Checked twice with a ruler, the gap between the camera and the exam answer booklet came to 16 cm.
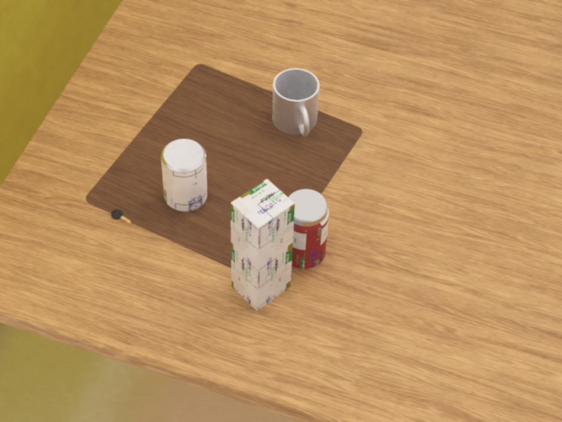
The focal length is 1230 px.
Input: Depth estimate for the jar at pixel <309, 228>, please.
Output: 194 cm.
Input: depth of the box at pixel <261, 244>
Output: 185 cm.
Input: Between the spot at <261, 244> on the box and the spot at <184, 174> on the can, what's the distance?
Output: 24 cm.
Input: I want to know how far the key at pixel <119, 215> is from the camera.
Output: 208 cm.
